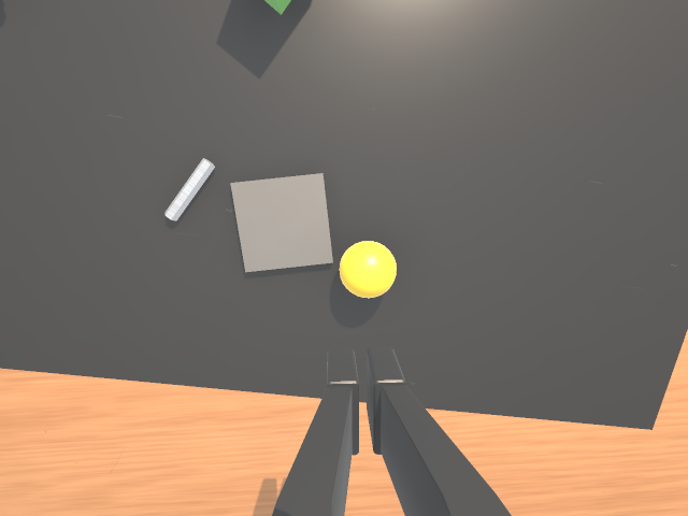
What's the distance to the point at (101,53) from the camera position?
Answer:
24.3 cm
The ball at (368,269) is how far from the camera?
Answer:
24.1 cm
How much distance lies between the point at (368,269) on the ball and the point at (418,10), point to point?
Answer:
17.3 cm
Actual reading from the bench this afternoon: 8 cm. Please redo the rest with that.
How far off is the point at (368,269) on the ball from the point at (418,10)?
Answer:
8 cm
